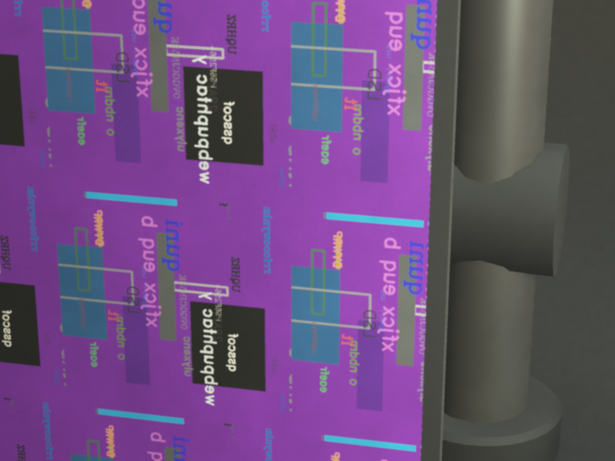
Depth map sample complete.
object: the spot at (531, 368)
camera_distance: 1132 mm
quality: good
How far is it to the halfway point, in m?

0.566 m

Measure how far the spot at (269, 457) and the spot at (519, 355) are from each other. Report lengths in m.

0.295 m

